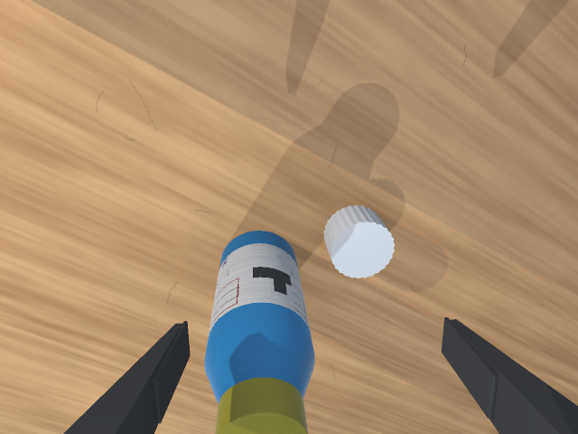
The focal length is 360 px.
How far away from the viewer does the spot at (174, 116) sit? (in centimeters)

~17.4 cm

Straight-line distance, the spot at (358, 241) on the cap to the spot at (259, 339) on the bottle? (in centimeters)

~7.9 cm

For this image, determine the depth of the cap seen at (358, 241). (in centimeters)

~18.6 cm

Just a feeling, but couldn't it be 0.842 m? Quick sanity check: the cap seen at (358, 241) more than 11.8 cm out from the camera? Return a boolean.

True

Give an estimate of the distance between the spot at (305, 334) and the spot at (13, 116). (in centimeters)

~16.5 cm

